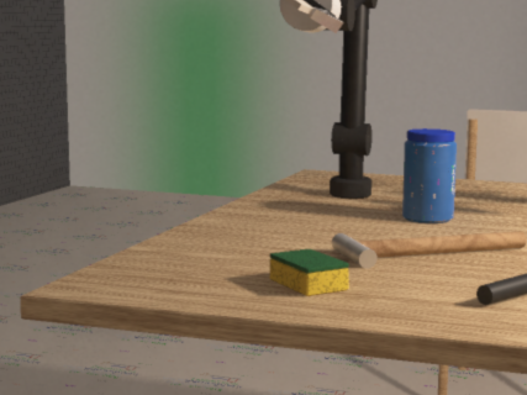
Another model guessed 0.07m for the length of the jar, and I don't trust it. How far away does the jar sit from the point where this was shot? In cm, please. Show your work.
Physical size ≈ 15.5 cm
Endpoints: (427, 223), (430, 129)
Apparent size = √((430 - 427)² + (223 - 129)²) = 94 px
Focal length ≈ 1030 px
Distance = focal length · physical size / apparent size = 1030 · 15.5 / 94 = 169.8 cm
